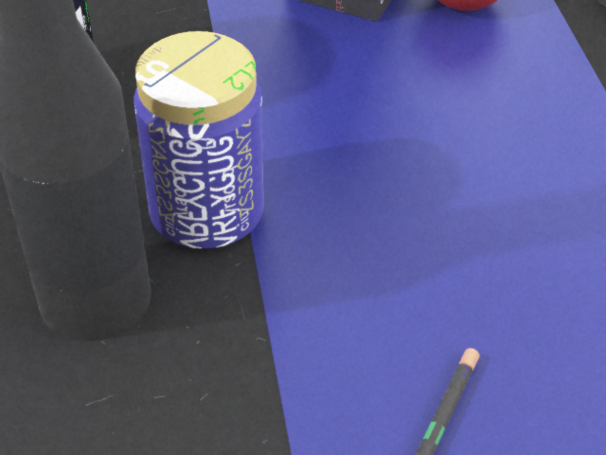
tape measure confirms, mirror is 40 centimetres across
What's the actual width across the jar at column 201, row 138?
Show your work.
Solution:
Depth: about 54.9 cm
Edge pixels: (139, 141), (261, 138)
Span in the image = sqrt((261 - 139)^2 + (141 - 138)^2) = 122 px
Focal length: about 1050 px
Physical span = depth * span in the image / focal length = 54.9 * 122 / 1050 = 6.4 cm
